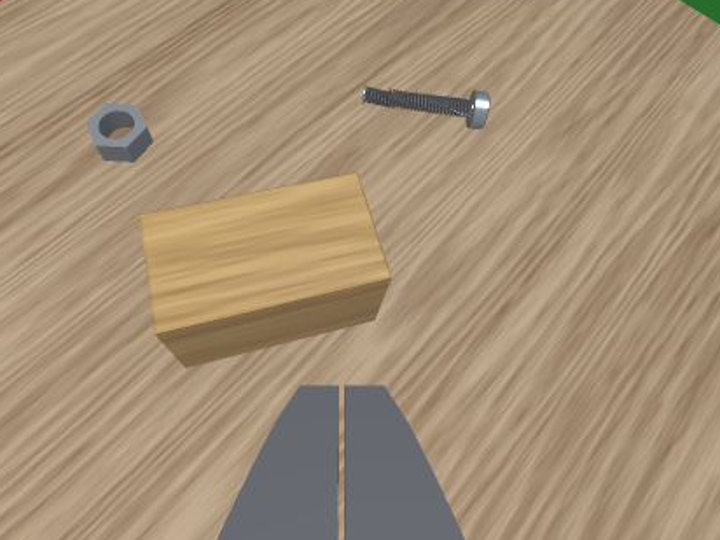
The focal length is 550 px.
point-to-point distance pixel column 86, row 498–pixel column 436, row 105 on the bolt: 17.8cm
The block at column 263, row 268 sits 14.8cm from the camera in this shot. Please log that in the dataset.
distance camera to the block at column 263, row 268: 14.8cm
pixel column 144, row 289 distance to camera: 18.6cm
